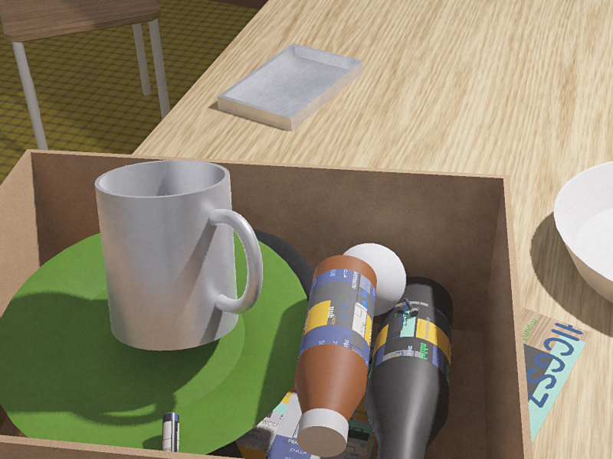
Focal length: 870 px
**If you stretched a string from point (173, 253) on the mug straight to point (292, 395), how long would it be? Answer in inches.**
7.9 in

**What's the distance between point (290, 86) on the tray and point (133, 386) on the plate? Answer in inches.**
25.5 in

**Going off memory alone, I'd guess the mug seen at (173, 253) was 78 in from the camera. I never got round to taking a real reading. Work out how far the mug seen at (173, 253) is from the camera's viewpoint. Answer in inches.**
21.9 in

